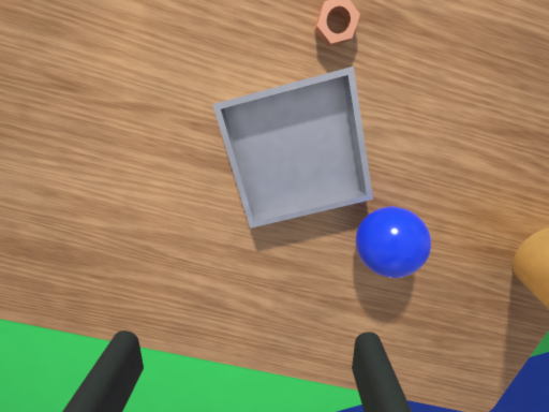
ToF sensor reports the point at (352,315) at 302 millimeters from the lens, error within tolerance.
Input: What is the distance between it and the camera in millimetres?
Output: 302 millimeters.
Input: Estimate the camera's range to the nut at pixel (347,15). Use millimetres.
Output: ~207 millimeters.
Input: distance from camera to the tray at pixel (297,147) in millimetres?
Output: ~242 millimeters.
